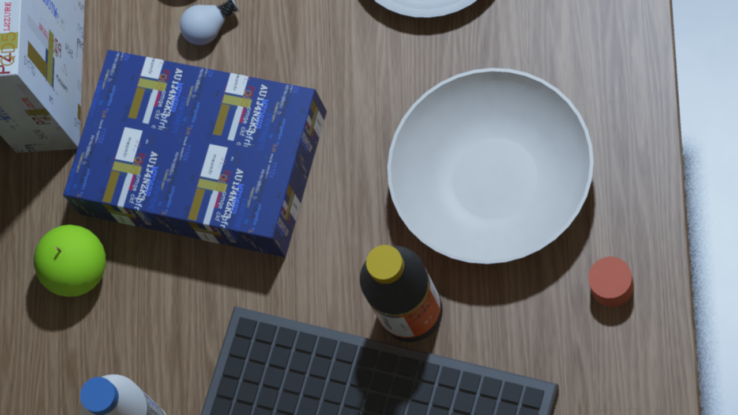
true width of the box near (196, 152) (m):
0.21
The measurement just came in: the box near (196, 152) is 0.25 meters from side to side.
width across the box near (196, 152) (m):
0.25
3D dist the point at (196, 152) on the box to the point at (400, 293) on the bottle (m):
0.31
